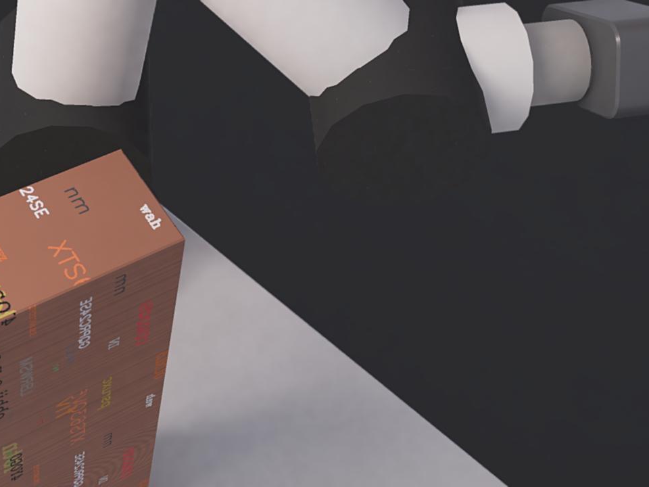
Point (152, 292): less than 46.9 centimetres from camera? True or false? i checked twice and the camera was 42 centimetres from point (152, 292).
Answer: true
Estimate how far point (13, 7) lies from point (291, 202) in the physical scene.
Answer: Straight line: 48.1 centimetres.
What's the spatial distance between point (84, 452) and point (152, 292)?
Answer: It comes to 10.2 centimetres.
